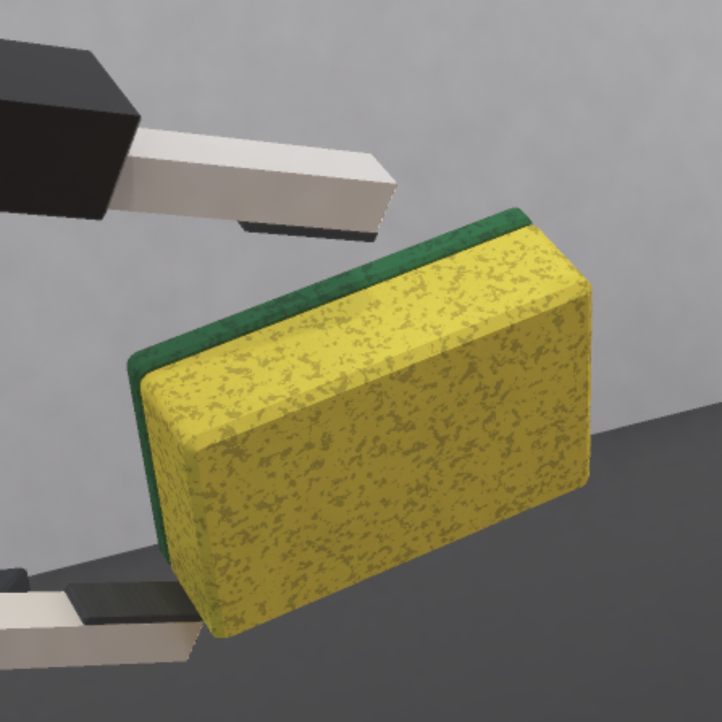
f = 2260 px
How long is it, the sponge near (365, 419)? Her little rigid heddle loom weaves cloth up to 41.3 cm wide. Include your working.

Depth ~ 46.9 cm
Edge pixels: (153, 505), (590, 338)
Apparent size = sqrt((590 - 153)**2 + (505 - 338)**2) = 468 px
True size = depth * apparent size / focal length = 46.9 * 468 / 2260 = 9.7 cm
